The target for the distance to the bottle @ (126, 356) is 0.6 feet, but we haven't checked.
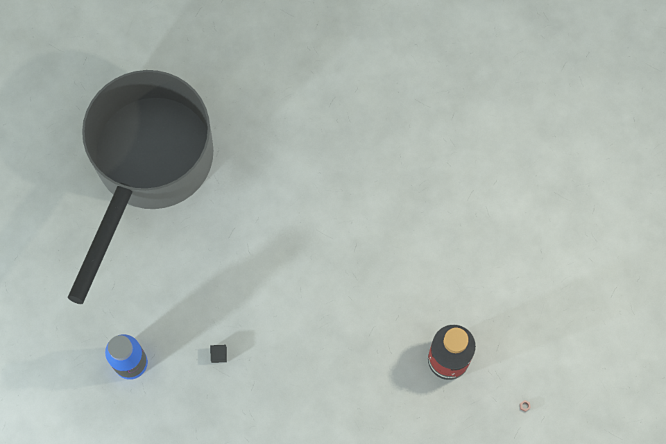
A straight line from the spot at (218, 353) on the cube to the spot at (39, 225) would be 1 foot long.
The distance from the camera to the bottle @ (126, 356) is 6.3 feet.
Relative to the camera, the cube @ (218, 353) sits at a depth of 6.6 feet.
